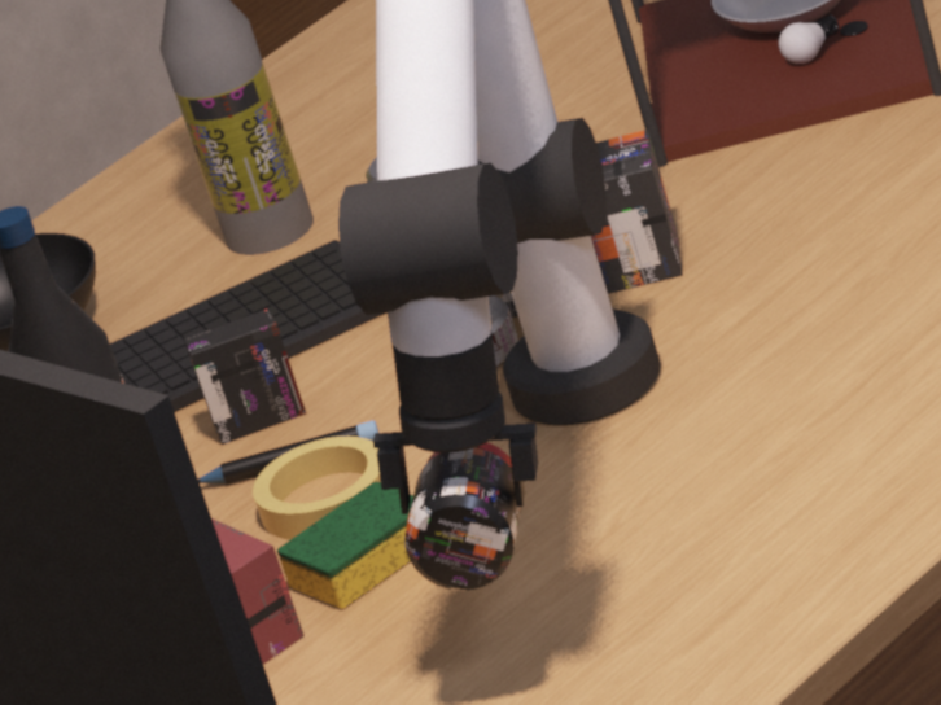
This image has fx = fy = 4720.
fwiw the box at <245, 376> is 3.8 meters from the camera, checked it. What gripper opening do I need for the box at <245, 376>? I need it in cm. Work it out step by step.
Distance ≈ 380.0 cm, as given
Endpoints: (203, 391), (288, 361)
Span in pixels = √((288 − 203)² + (391 − 361)²) = 90 px
True span = distance × span in pixels / focal length = 380.0 × 90 / 4720 = 7.2 cm
